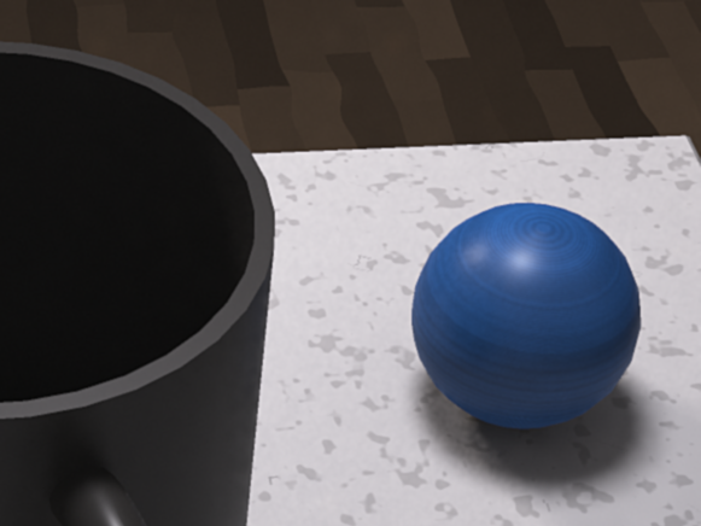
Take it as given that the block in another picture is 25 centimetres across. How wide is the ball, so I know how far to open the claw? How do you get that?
Distance from the camera ≈ 38.9 cm
Opposite edges: (445, 396), (606, 235)
Size in pixels = √((606 − 445)² + (396 − 235)²) = 228 px
Focal length ≈ 2100 px
Physical size = distance from the camera × size in pixels / focal length = 38.9 × 228 / 2100 = 4.2 cm
